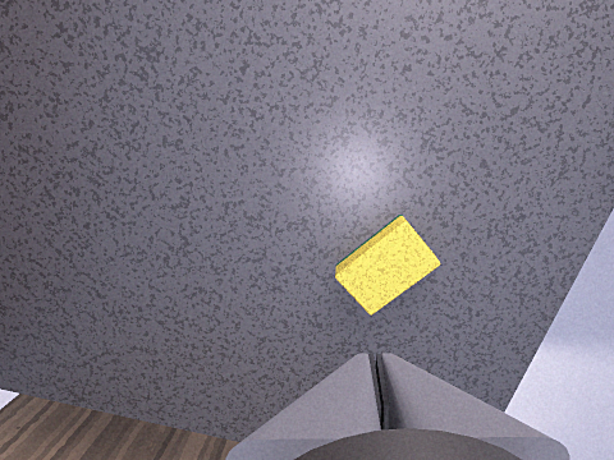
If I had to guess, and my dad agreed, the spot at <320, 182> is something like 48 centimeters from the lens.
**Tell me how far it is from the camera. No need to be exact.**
It's about 41 centimeters away.

